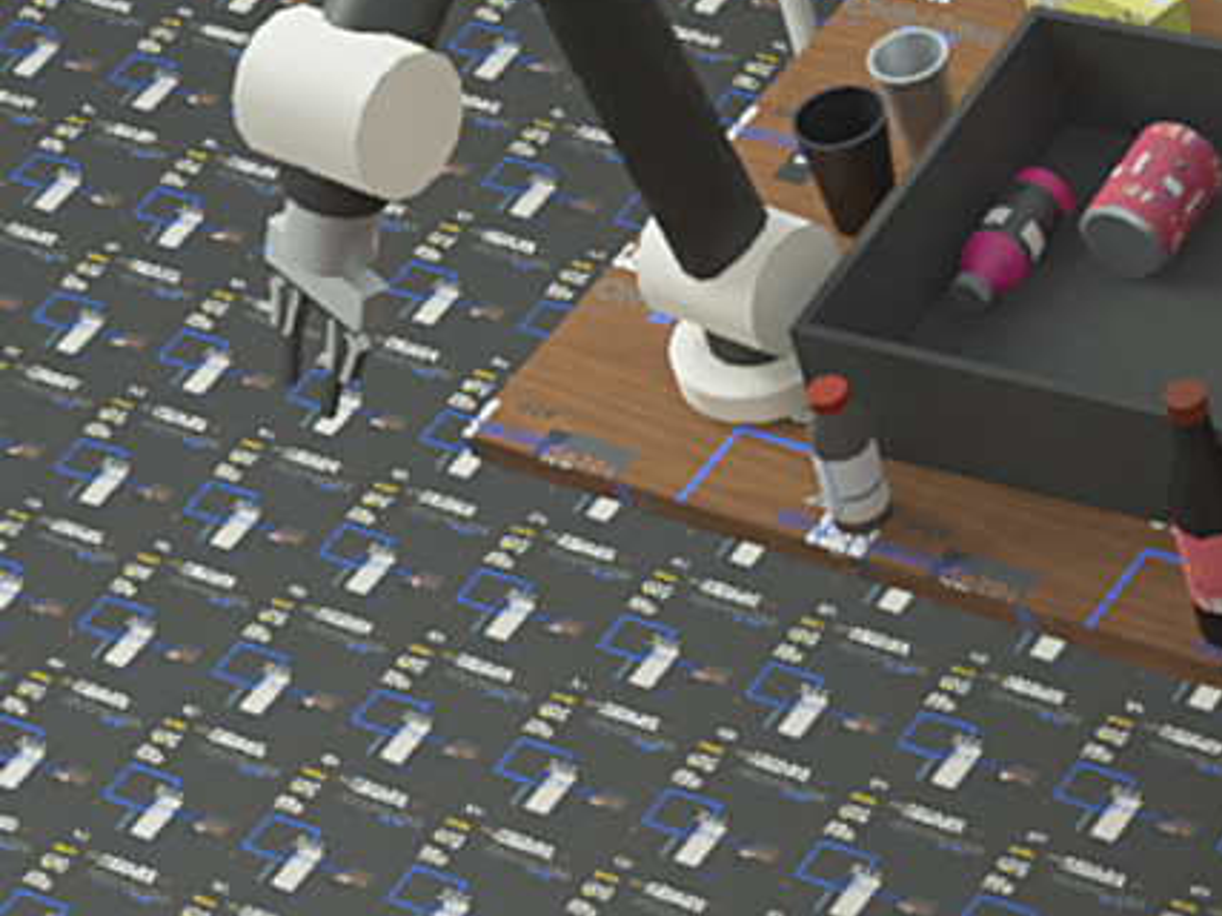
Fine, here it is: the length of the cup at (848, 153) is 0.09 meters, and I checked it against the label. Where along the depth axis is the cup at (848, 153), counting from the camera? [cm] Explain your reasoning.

Real size ≈ 9.0 cm, as given
Edge pixels: (825, 88), (878, 206)
Size in pixels = √((878 − 825)² + (206 − 88)²) = 129 px
Focal length ≈ 5950 px
Distance from the camera = focal length × real size / size in pixels = 5950 × 9.0 / 129 = 415.1 cm
